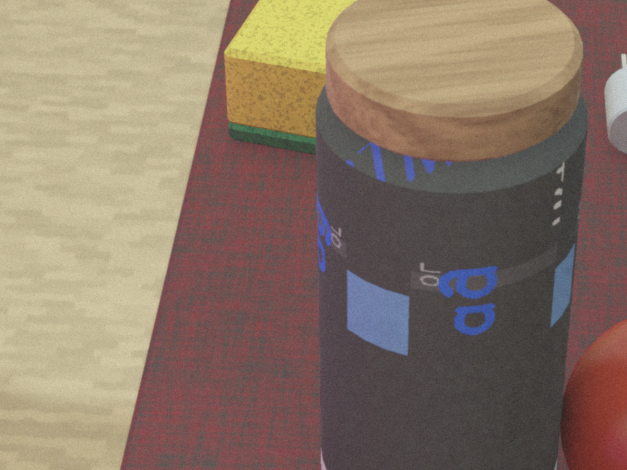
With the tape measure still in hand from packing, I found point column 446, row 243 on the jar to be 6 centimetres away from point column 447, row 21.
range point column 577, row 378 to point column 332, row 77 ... 14 centimetres.
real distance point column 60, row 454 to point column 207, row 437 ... 149 centimetres.
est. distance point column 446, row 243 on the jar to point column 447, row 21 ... 6 centimetres.
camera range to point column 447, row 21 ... 51 centimetres.
